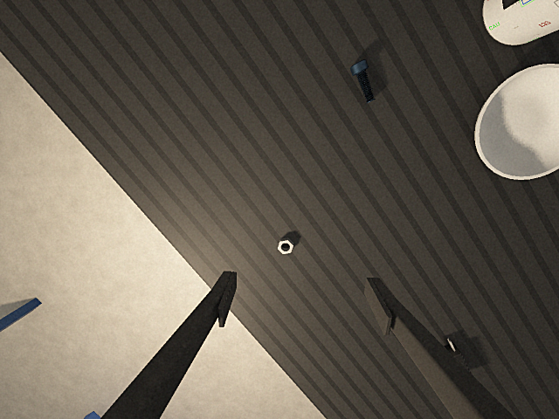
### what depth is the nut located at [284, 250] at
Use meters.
0.302 metres

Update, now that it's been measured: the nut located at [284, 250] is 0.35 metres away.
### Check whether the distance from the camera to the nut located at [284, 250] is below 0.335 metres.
No

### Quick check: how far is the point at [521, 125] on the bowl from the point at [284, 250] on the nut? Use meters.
0.311 metres

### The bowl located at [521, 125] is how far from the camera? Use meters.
0.29 metres

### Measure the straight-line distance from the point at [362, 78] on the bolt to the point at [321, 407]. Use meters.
0.494 metres

